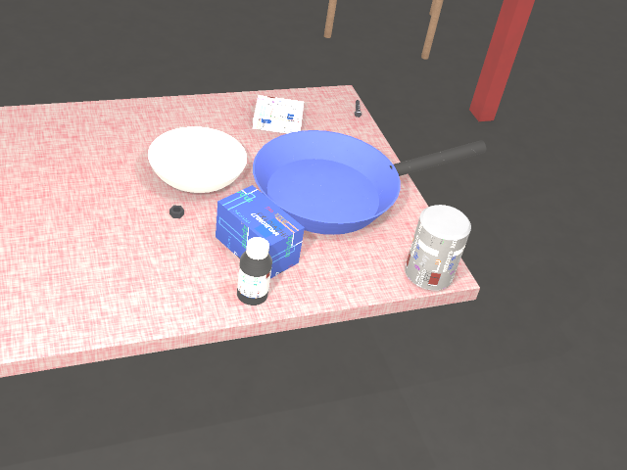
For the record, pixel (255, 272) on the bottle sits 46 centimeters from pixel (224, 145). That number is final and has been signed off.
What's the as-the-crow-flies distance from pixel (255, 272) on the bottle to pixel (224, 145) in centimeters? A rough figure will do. 46 centimeters
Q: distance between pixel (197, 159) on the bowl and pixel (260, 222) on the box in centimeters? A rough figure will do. Approximately 35 centimeters
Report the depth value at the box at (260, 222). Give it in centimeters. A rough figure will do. Approximately 150 centimeters
